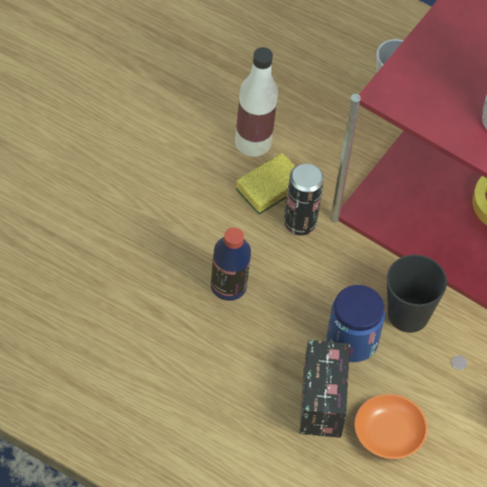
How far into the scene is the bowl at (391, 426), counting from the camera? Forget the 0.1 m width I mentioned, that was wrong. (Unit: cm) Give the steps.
Actual span ≈ 10.8 cm
Edge pixels: (355, 426), (427, 426)
Apparent span = 427 − 355 = 72 px
Focal length ≈ 2260 px
Depth = focal length × actual span / apparent span = 2260 × 10.8 / 72 = 339.0 cm
